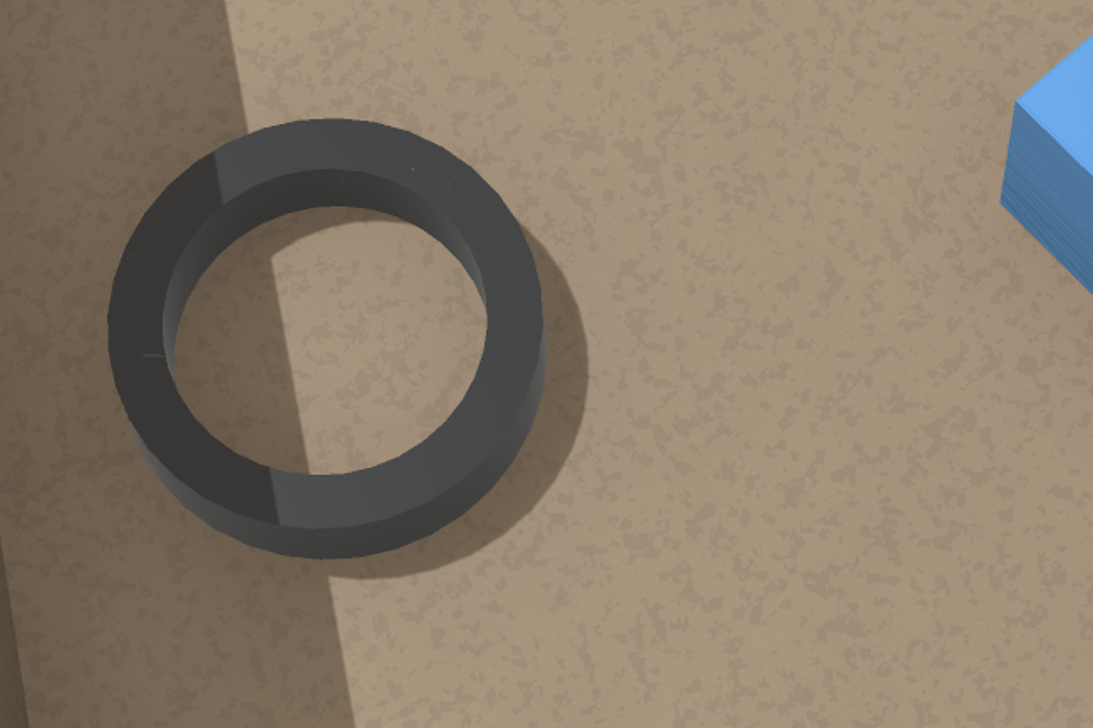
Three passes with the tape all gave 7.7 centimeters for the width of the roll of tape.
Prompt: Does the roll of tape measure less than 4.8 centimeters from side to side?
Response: no

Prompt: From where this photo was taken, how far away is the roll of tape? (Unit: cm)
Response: 82.7 centimeters

